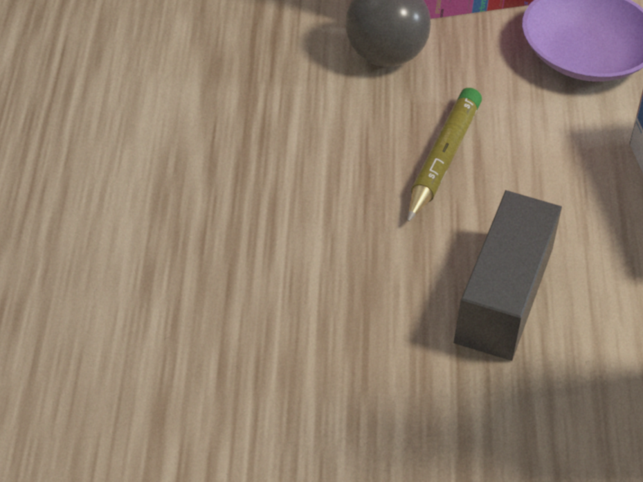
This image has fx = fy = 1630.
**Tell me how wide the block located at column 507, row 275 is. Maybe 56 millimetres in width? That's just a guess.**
38 millimetres.

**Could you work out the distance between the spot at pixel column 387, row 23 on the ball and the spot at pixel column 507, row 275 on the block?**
218 millimetres.

